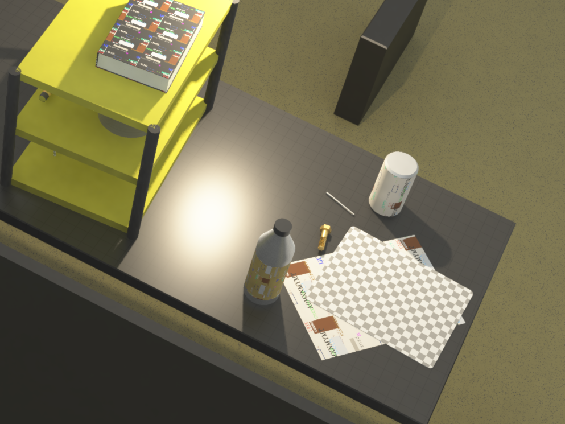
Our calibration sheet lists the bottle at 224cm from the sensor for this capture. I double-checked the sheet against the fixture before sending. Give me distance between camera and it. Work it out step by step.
Depth ~ 224.0 cm (your figure)
So the depth is 224.0 cm.
